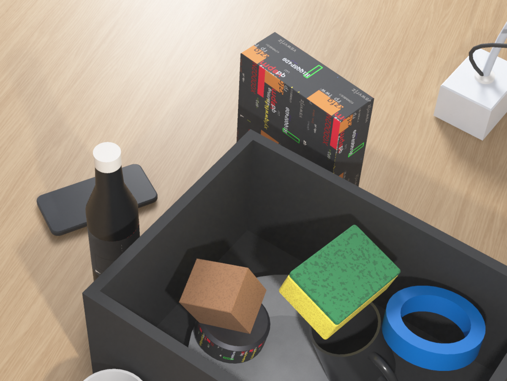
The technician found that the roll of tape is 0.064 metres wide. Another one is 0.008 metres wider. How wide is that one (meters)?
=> 0.072
